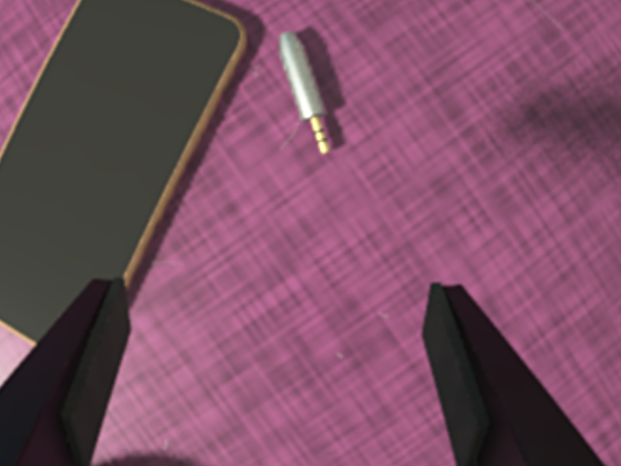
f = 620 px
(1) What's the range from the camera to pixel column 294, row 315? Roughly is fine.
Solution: 23 centimeters
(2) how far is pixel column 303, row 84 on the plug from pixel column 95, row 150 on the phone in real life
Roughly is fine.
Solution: 8 centimeters
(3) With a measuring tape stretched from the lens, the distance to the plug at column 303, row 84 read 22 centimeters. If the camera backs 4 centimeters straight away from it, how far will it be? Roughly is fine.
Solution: 26 centimeters
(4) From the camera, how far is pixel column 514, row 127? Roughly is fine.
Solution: 23 centimeters
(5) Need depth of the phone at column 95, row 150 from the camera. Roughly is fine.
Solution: 22 centimeters
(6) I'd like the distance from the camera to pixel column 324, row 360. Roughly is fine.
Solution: 23 centimeters
